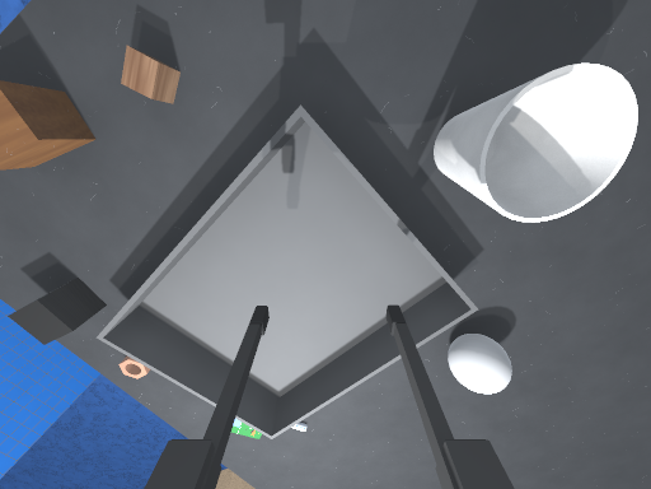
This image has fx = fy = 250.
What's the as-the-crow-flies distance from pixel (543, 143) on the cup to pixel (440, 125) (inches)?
3.1
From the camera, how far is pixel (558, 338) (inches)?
13
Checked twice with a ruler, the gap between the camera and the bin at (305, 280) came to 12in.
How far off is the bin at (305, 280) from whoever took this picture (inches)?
12
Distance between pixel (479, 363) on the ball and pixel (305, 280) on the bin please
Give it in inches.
8.9
